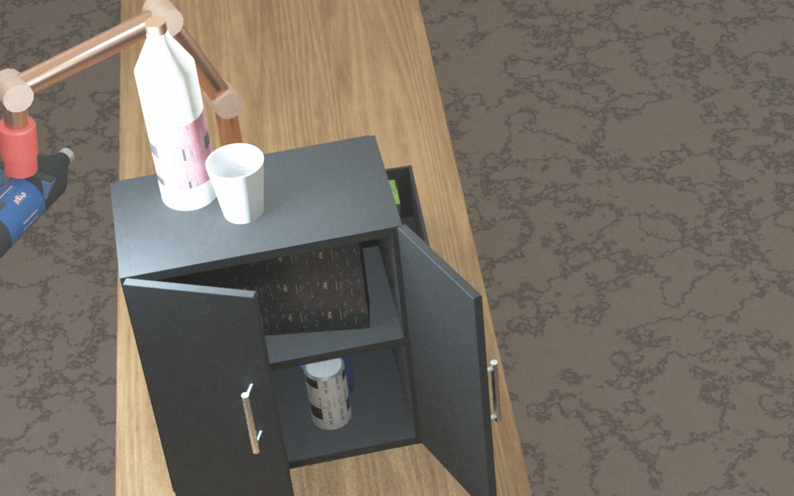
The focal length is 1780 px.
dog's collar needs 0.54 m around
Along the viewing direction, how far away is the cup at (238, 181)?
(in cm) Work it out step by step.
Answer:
Real size ≈ 11.7 cm
Endpoints: (234, 144), (234, 222)
Apparent size = 222 - 144 = 78 px
Depth = focal length × real size / apparent size = 1780 × 11.7 / 78 = 267.0 cm
